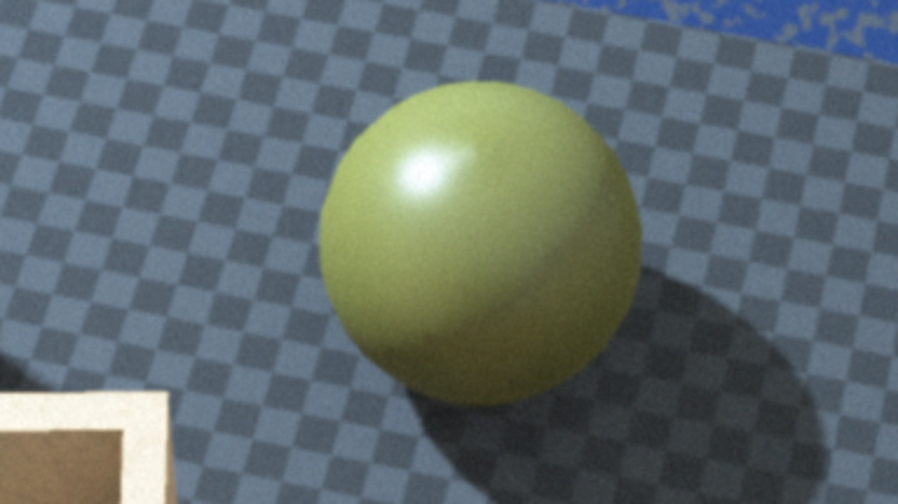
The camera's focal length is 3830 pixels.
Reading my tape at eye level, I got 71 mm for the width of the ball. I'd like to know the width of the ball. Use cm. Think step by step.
True size = 7.1 cm, as given
Answer: 7.1 cm
